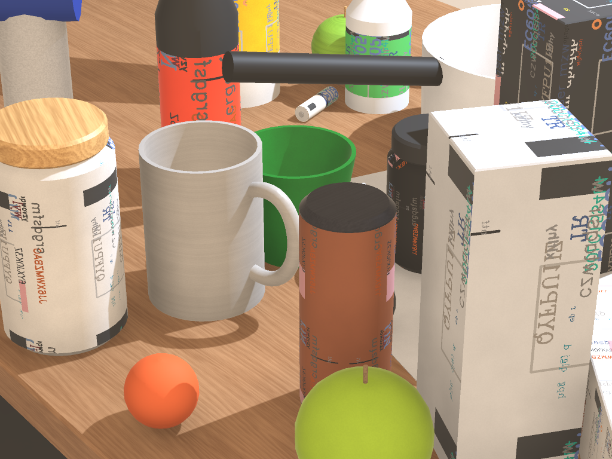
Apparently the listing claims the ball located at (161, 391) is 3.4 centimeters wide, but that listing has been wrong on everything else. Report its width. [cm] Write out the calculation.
Distance ≈ 76.8 cm
Edges: (124, 390), (198, 390)
Size in pixels = 198 − 124 = 74 px
Focal length ≈ 1370 px
True size = distance × size in pixels / focal length = 76.8 × 74 / 1370 = 4.1 cm
